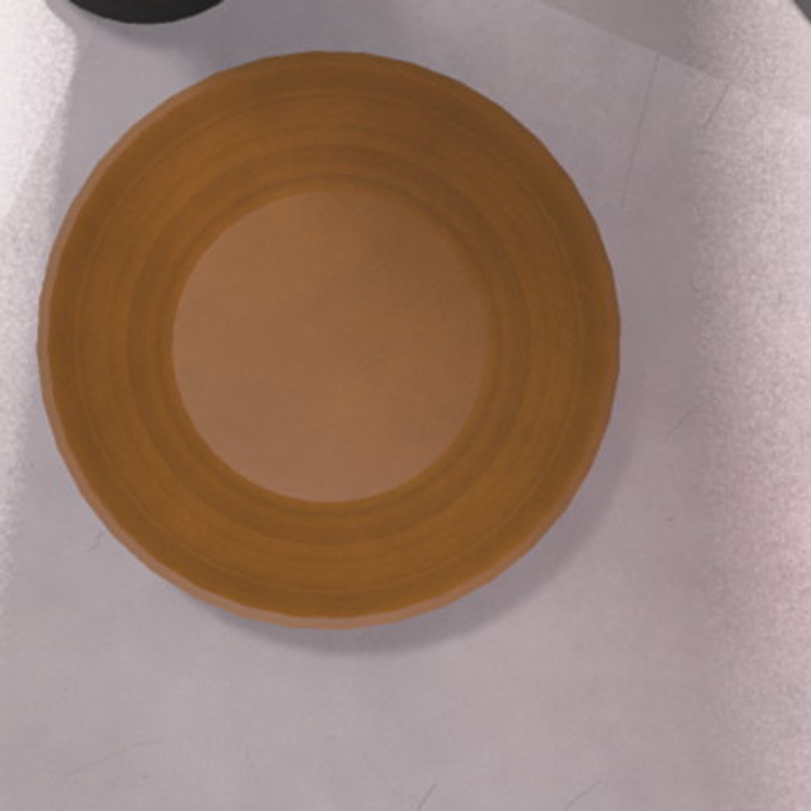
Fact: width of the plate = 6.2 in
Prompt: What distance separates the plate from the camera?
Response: 17.4 in

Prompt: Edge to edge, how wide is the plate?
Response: 6.2 in

